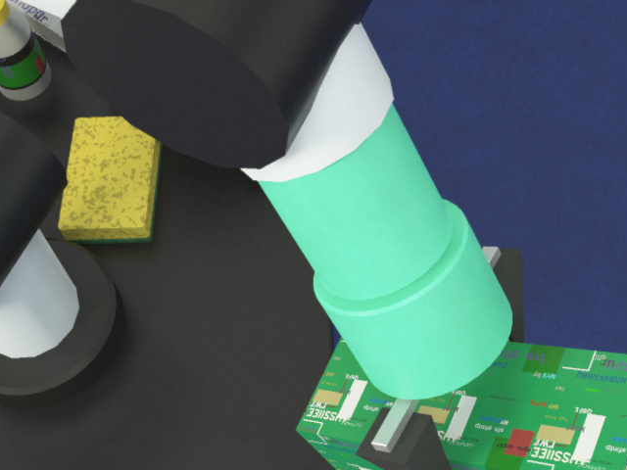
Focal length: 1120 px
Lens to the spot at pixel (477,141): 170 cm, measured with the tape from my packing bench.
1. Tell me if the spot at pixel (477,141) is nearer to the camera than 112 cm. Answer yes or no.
no
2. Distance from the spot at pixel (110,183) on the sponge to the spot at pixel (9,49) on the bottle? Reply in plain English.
It comes to 14 cm.
